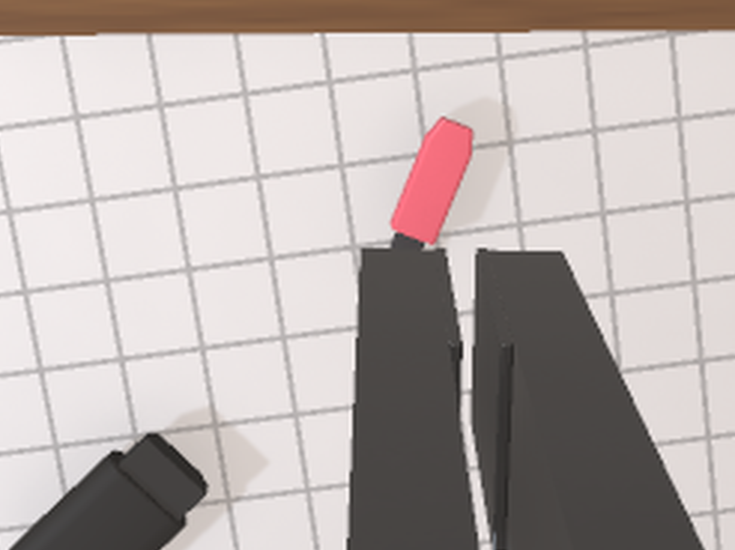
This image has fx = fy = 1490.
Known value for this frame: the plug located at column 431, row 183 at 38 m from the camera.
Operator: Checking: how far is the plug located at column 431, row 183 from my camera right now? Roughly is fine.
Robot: About 38 cm, going by the photo. Is 38 m a typo?
